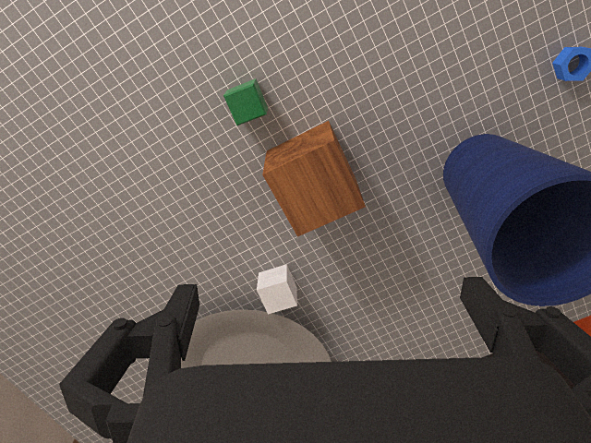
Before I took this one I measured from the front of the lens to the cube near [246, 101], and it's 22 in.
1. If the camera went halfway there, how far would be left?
11 in
